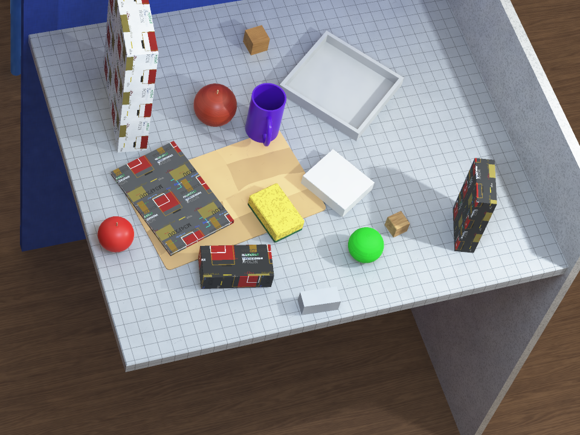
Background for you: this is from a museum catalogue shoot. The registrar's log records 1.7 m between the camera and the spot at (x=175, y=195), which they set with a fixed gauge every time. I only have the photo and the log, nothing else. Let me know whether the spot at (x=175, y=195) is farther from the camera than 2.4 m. no
